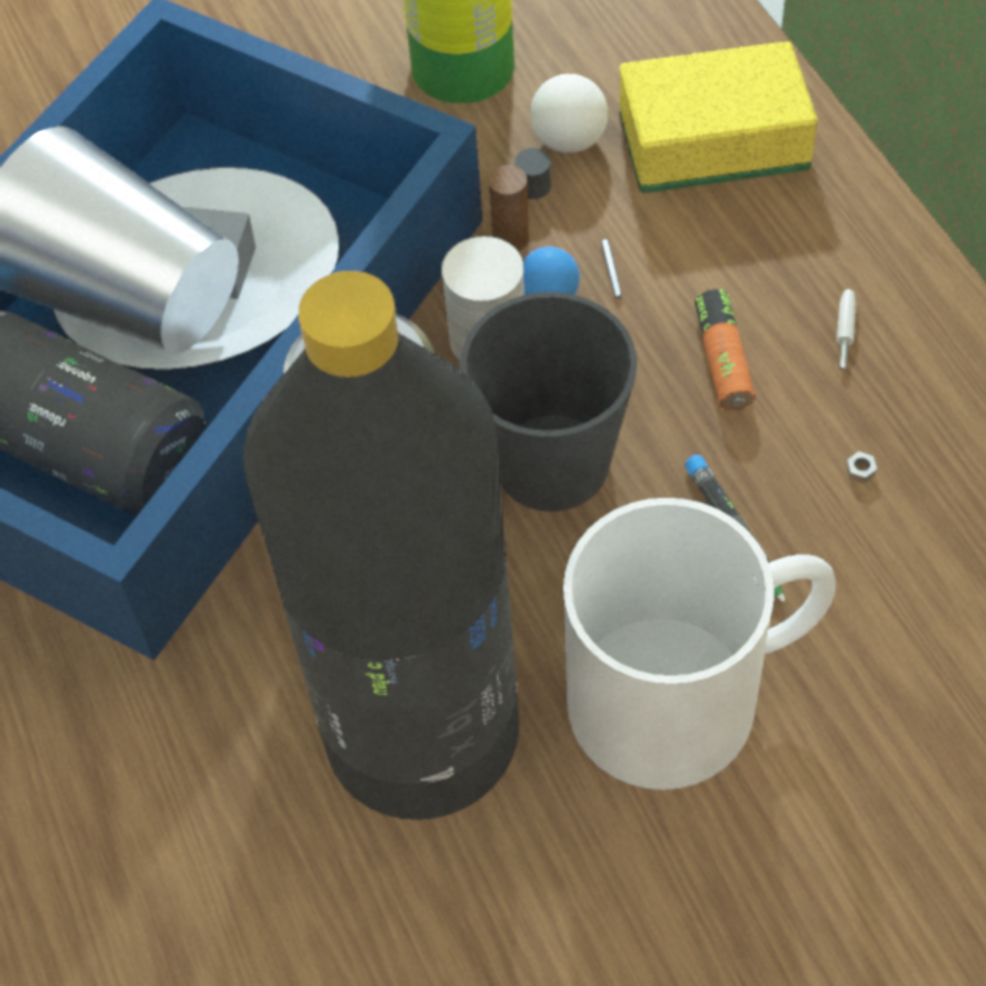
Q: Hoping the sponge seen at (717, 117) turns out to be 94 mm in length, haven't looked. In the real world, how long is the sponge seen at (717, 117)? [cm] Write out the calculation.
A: Distance ≈ 100.4 cm
Opposite edges: (623, 129), (810, 103)
Span in the image = sqrt((810 - 623)^2 + (129 - 103)^2) = 189 px
Focal length ≈ 1850 px
Physical span = distance * span in the image / focal length = 100.4 * 189 / 1850 = 10.3 cm
